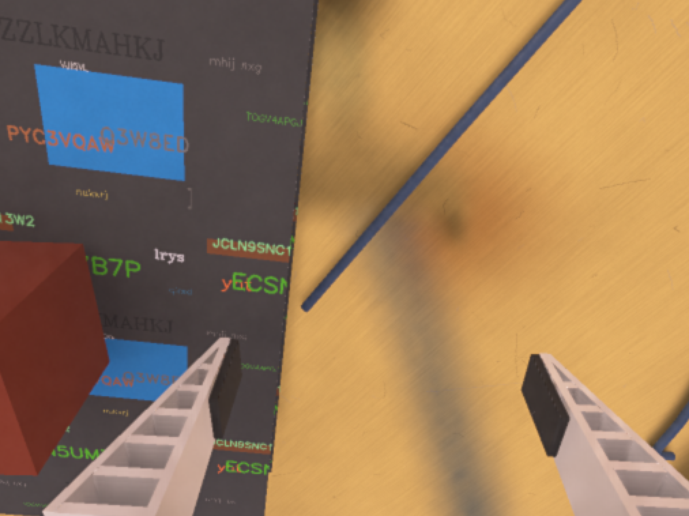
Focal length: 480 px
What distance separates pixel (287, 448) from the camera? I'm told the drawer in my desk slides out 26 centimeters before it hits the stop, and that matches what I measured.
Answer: 21 centimeters
